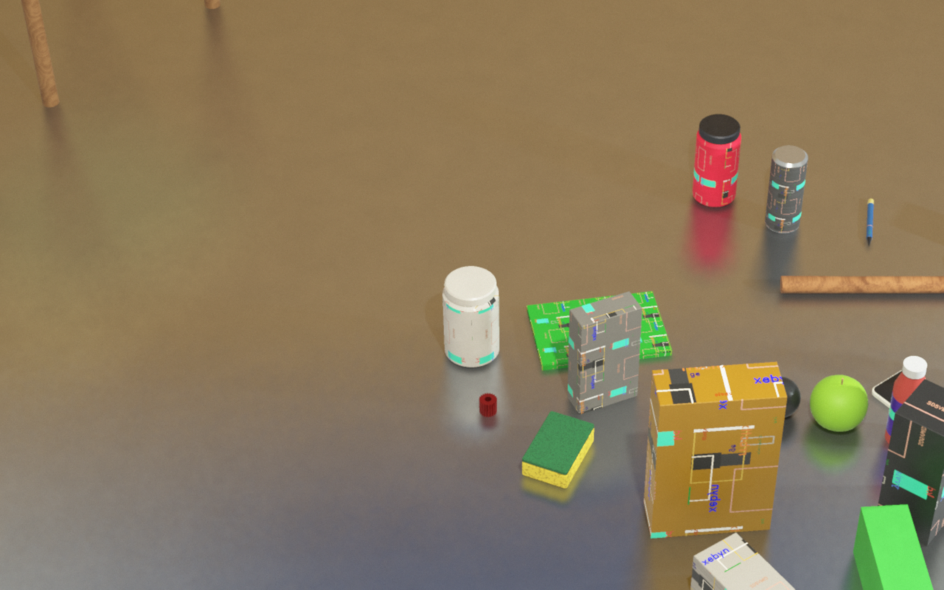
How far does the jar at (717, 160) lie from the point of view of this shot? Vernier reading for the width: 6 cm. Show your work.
Real size ≈ 6.0 cm, as given
Edges: (694, 158), (738, 162)
Apparent size = √((738 - 694)² + (162 - 158)²) = 44 px
Focal length ≈ 1880 px
Distance = focal length · real size / apparent size = 1880 · 6.0 / 44 = 256.4 cm
